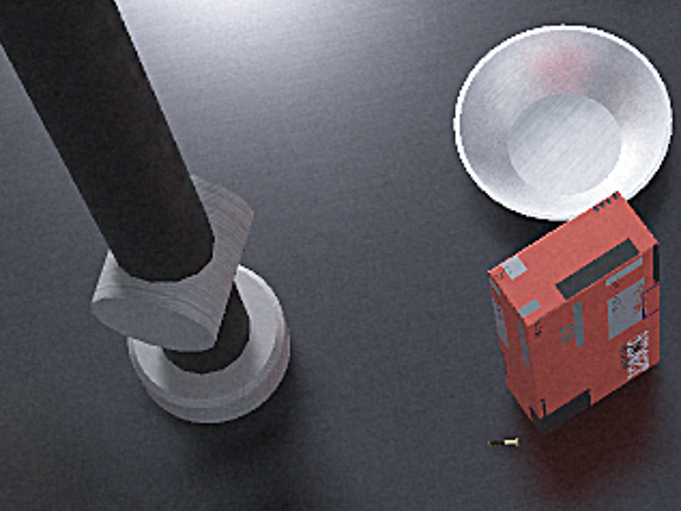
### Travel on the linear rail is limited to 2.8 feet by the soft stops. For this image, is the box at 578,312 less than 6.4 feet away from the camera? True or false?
true

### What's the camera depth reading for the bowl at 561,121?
5.1 feet

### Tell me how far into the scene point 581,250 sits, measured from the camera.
4.4 feet

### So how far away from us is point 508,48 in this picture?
5.1 feet

